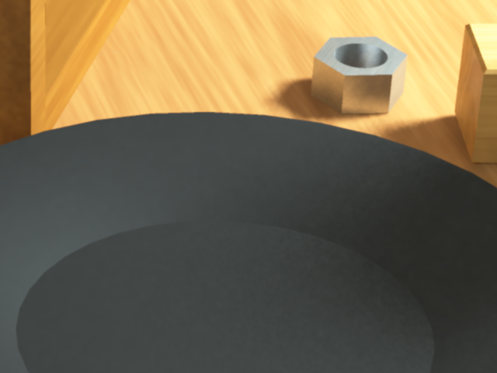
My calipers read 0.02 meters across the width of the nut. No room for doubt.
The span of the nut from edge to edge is 0.02 meters.
